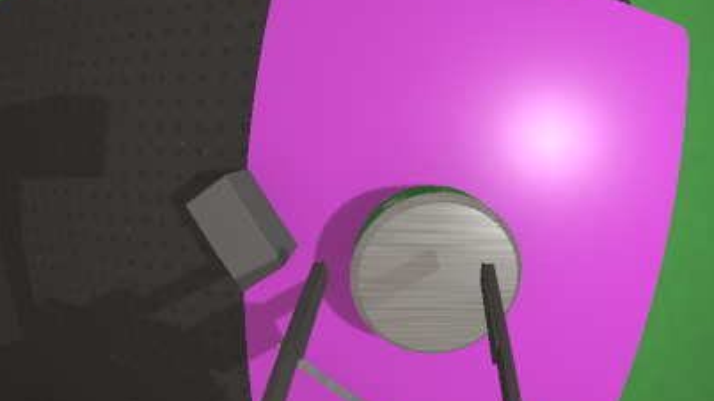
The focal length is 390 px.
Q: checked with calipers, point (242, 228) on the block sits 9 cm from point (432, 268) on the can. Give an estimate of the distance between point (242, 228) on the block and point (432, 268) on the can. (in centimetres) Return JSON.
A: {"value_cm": 9}
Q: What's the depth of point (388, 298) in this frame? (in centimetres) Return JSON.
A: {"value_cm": 17.9}
